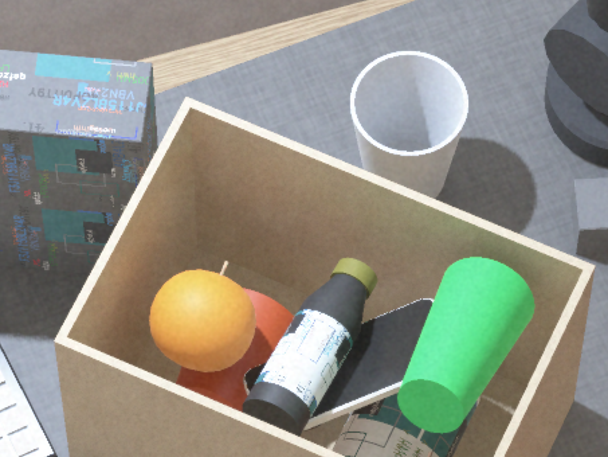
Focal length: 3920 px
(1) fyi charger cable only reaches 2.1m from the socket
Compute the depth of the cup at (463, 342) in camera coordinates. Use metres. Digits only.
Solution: 2.56
